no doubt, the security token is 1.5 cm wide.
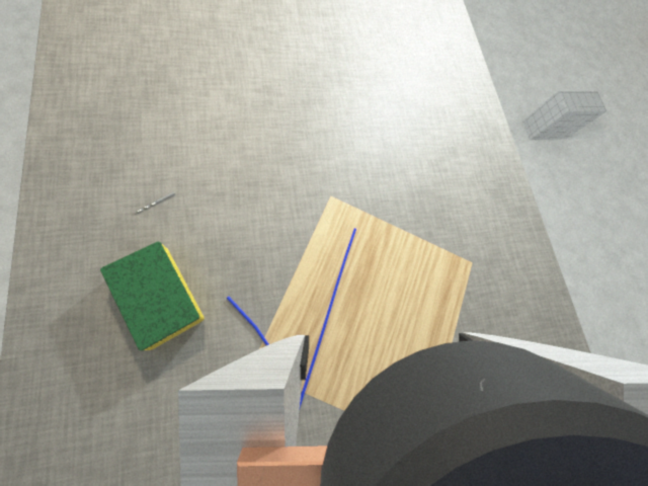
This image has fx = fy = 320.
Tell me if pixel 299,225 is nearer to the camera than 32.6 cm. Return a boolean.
false

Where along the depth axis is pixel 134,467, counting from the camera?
33.9 cm

